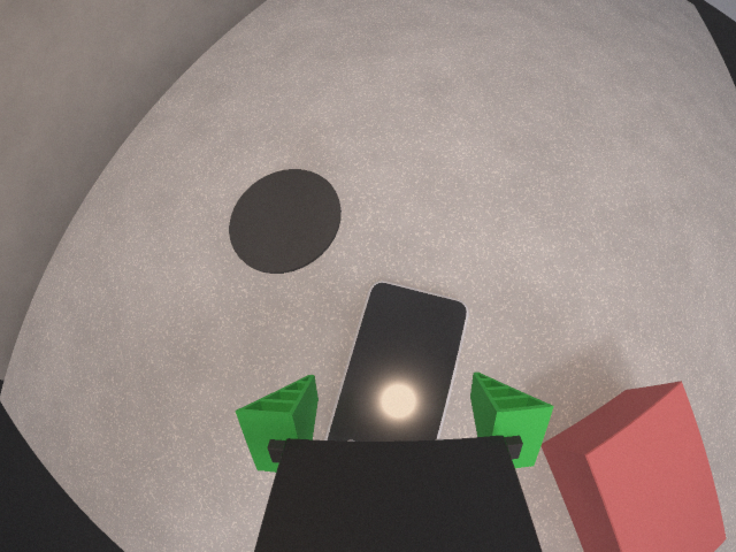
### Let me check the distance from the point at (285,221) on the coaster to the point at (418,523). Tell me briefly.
~258 mm

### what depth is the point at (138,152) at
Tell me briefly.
Somewhere near 364 mm.

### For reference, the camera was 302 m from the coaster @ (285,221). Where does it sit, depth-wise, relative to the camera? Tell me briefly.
I think there's been a mix-up: it looks like 302 mm, not 302 m.

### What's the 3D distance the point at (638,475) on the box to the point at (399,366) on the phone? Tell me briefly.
Somewhere around 179 mm.

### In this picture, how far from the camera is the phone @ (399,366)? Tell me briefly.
Maybe 248 mm.

